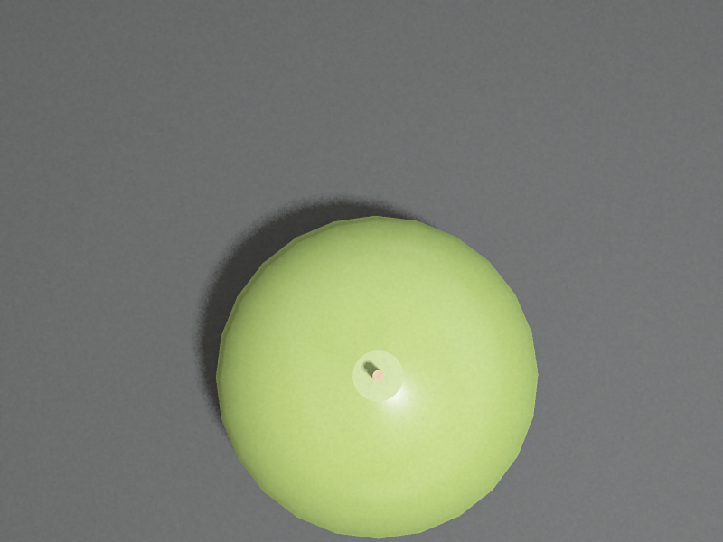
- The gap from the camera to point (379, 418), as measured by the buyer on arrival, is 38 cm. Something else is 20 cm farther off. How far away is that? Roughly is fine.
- 58 cm
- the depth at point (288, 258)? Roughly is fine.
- approximately 40 cm
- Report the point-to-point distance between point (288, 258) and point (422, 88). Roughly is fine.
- approximately 10 cm
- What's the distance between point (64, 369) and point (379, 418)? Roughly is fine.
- approximately 13 cm
